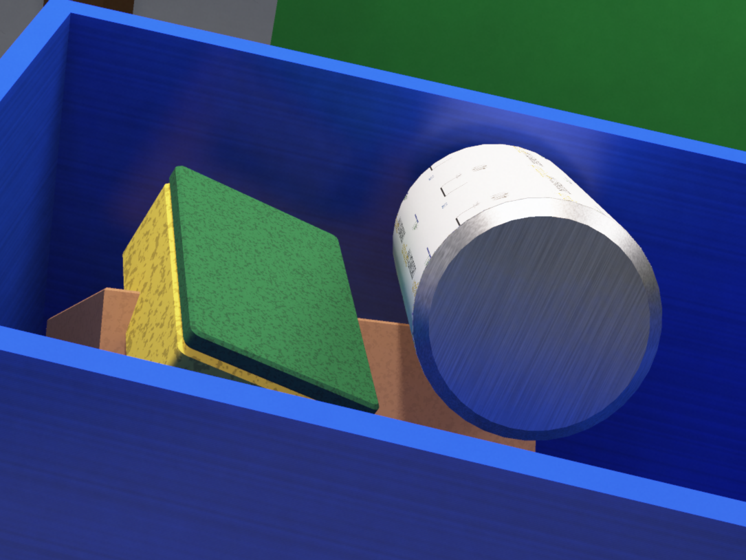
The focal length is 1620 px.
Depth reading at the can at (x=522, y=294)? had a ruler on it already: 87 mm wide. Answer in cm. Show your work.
Physical span = 8.7 cm, as given
Edges: (431, 386), (600, 206)
Span in pixels = √((600 - 431)² + (386 - 206)²) = 247 px
Distance from the camera = focal length · physical span / span in pixels = 1620 · 8.7 / 247 = 57.1 cm
